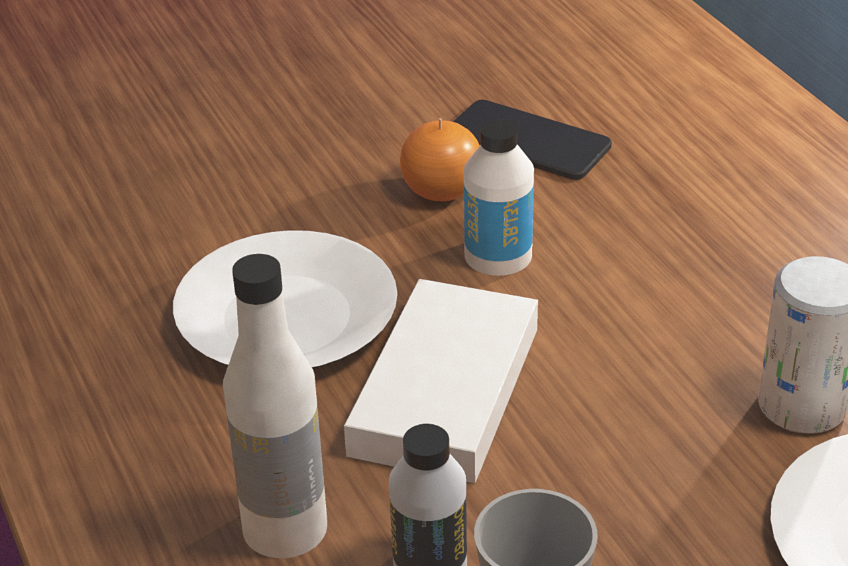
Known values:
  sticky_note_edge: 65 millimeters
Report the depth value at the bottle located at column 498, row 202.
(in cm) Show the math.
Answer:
Real size ≈ 13.5 cm
Edges: (498, 119), (498, 275)
Size in the image = 275 - 119 = 156 px
Focal length ≈ 1620 px
Depth = focal length * real size / size in the image = 1620 * 13.5 / 156 = 140.2 cm
